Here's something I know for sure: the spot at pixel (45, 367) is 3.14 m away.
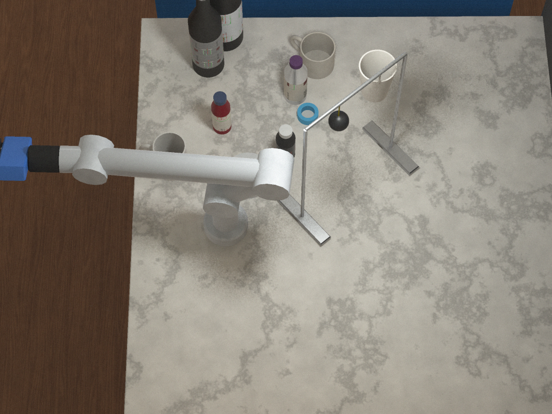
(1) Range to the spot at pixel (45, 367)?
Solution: 3.14 m
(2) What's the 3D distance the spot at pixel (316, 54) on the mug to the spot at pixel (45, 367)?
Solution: 1.04 m
